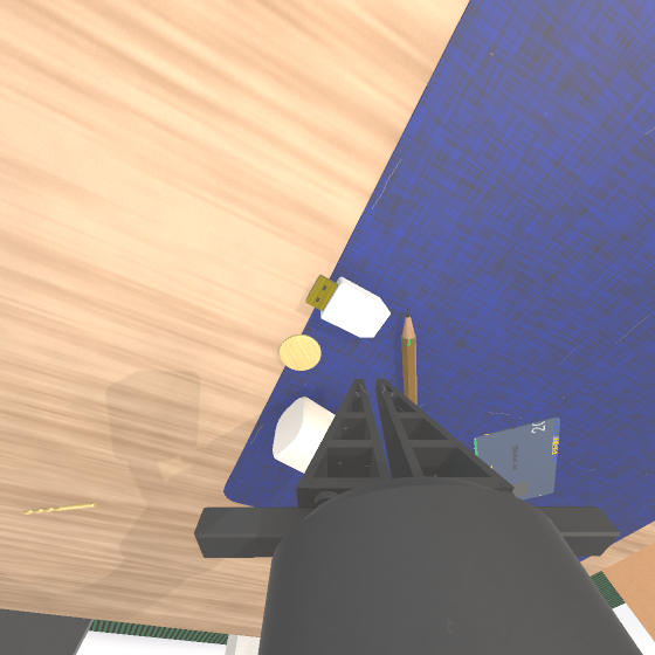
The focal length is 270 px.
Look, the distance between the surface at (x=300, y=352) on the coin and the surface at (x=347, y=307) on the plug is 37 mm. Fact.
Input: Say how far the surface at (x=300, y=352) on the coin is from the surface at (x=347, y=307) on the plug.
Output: 37 mm.
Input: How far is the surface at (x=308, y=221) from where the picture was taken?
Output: Approx. 112 mm.
